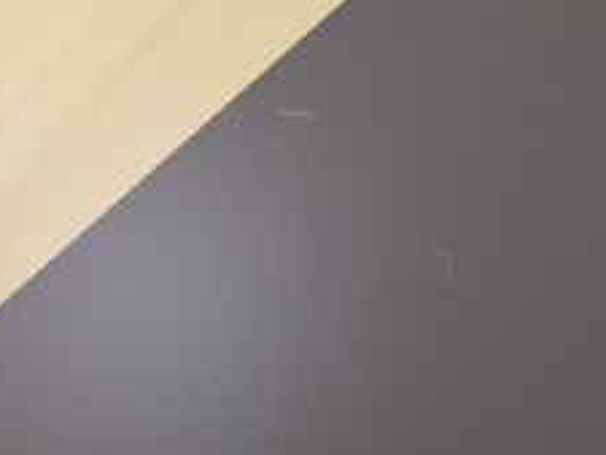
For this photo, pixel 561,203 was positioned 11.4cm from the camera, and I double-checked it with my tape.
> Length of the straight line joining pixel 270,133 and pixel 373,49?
1.6cm
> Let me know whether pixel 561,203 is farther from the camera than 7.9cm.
yes
